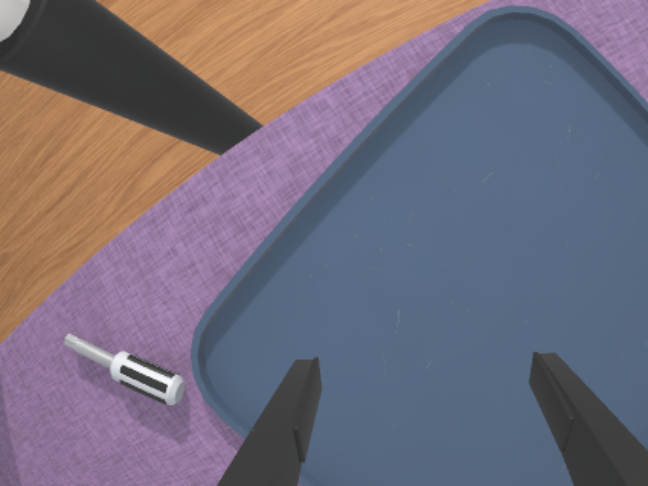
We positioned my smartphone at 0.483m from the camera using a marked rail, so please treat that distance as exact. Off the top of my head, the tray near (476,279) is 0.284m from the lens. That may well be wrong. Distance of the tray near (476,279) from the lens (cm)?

21.5

